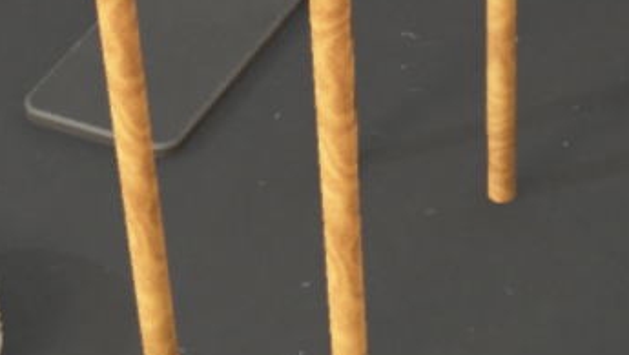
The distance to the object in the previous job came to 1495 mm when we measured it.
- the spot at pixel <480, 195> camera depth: 941 mm
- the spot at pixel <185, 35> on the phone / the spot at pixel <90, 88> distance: 52 mm
